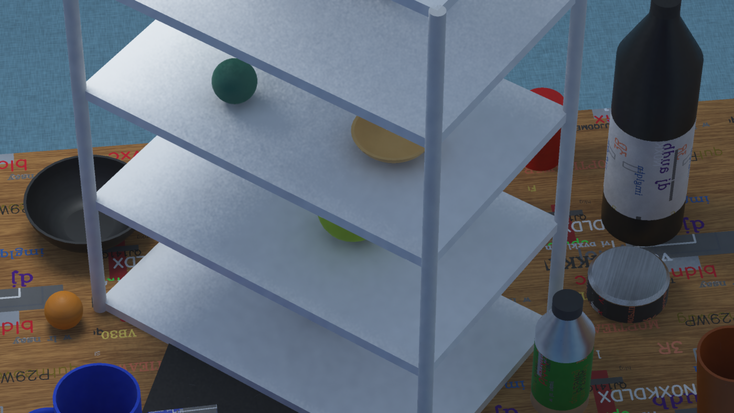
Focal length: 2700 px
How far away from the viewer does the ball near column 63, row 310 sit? 275 cm
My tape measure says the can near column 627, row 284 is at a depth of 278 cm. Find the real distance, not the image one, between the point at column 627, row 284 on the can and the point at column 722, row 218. 18 cm
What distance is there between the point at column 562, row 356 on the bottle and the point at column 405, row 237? 27 cm
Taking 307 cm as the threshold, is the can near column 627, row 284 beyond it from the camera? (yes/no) no
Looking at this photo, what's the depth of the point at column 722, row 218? 290 cm
